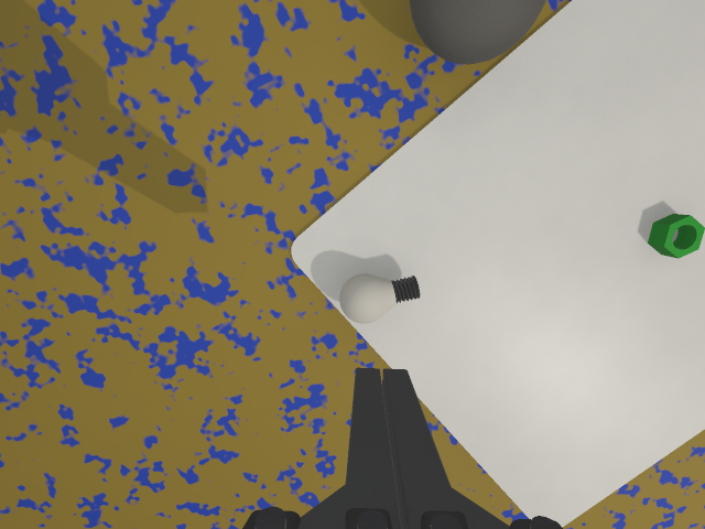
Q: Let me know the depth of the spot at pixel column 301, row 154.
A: 175 mm
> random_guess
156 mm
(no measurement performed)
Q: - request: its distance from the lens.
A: 175 mm
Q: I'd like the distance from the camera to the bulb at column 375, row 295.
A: 167 mm
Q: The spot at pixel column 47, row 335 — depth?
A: 187 mm
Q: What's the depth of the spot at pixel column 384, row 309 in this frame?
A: 172 mm
